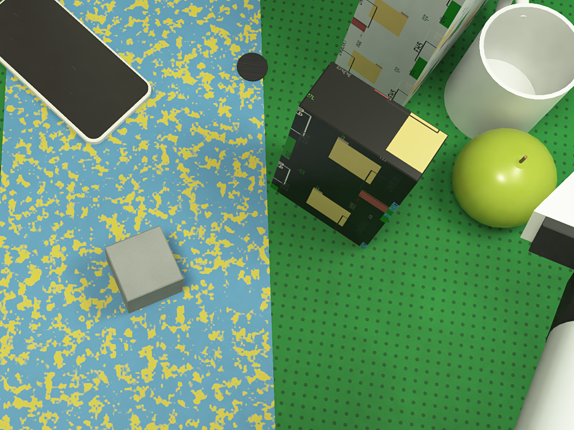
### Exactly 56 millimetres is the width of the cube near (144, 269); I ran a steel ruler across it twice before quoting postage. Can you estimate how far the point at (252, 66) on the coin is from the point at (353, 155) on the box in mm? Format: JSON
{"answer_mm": 241}

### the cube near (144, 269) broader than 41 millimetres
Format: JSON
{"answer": true}

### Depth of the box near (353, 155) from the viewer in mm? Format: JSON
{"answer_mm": 753}

